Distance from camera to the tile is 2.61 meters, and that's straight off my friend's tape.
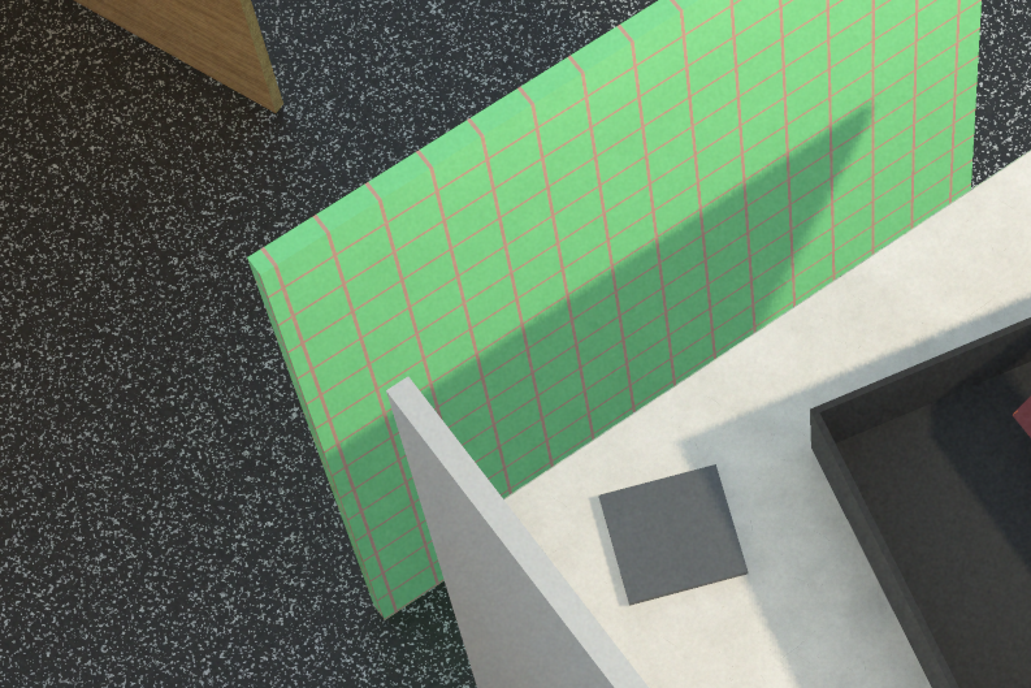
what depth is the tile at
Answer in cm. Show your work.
Distance = 261.0 cm (given)
Answer: 261.0 cm
